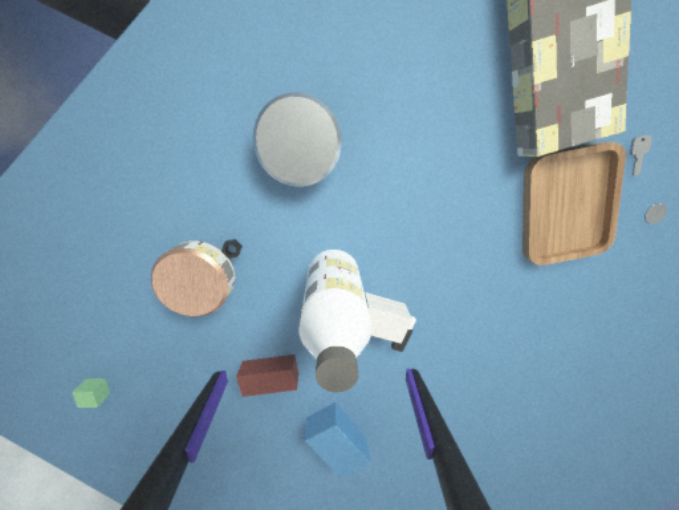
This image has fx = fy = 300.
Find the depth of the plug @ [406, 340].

15.6 inches

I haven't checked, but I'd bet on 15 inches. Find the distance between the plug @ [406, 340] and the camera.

15.6 inches

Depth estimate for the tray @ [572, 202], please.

13.7 inches

